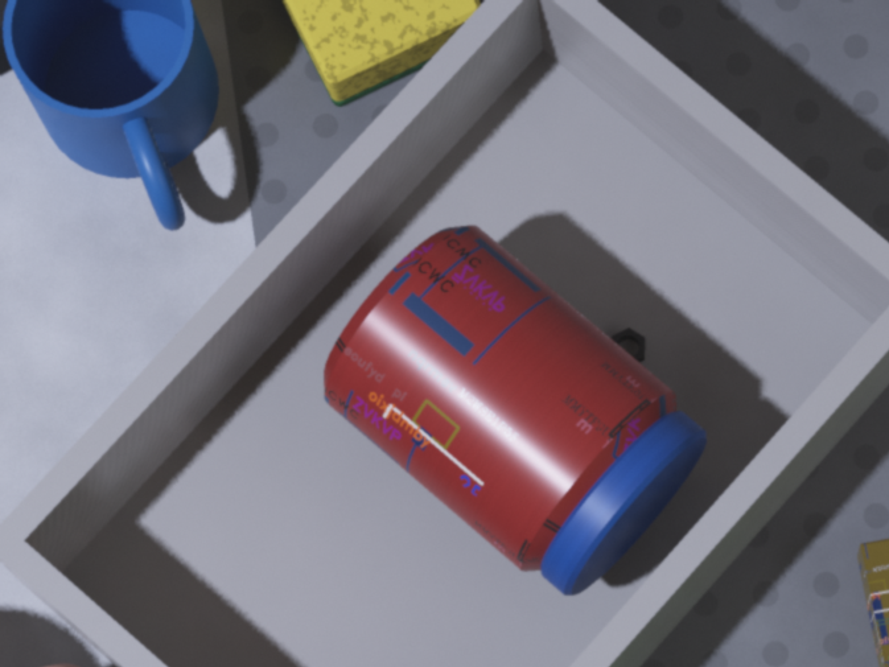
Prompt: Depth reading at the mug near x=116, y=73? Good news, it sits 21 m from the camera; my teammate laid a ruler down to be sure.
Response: It looks closer to 1.4 m, so I'd double-check that 21 m.

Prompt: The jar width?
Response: 0.09 m

